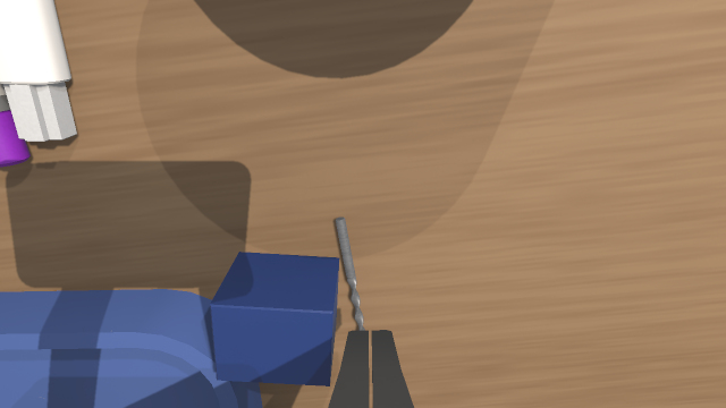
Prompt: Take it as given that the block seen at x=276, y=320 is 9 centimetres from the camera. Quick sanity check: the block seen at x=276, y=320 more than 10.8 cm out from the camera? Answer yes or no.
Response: no

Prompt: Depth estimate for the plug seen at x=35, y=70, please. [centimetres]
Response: 8.4

